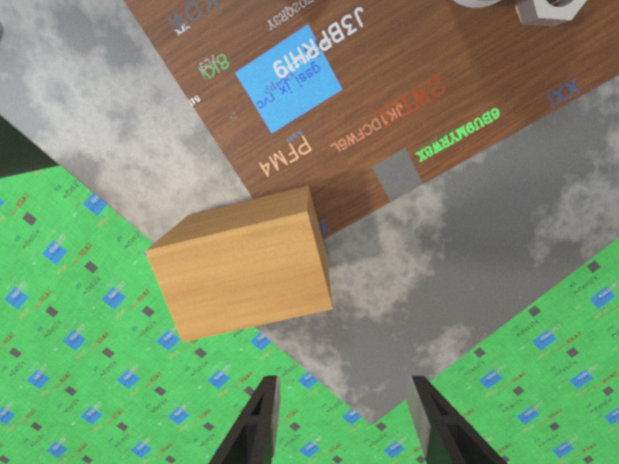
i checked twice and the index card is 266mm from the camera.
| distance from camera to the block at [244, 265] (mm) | 198 |
